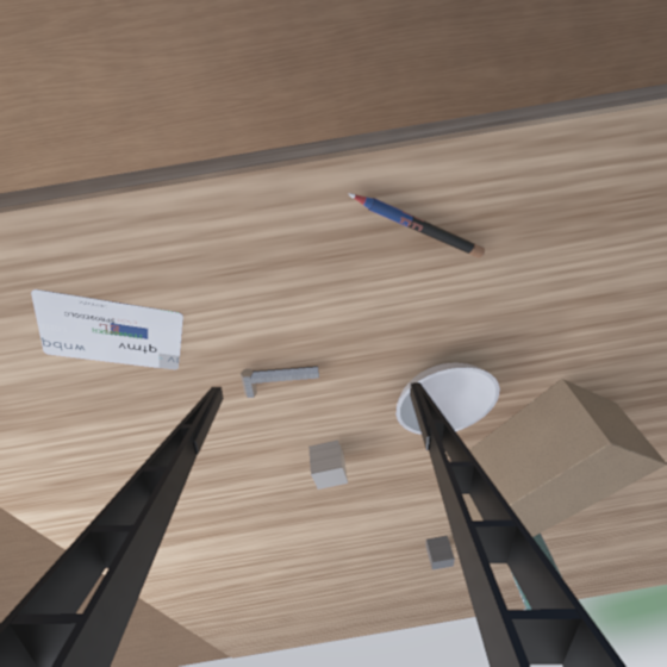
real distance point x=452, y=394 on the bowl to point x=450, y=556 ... 327 mm.
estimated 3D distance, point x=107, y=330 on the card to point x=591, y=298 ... 343 mm.
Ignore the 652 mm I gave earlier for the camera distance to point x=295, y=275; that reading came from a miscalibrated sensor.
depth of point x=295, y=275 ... 247 mm.
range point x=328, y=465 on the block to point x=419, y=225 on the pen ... 229 mm.
